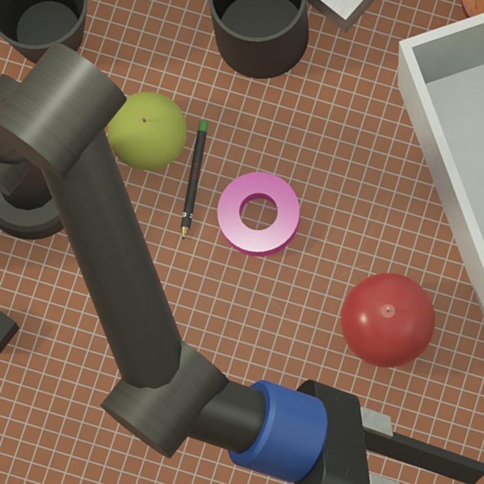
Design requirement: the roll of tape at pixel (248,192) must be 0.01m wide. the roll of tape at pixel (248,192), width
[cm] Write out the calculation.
Depth ≈ 216.1 cm
Opposite edges: (219, 220), (299, 208)
Apparent size = sqrt((299 - 219)^2 + (220 - 208)^2) = 81 px
Focal length ≈ 2630 px
Actual size = depth * apparent size / focal length = 216.1 * 81 / 2630 = 6.7 cm
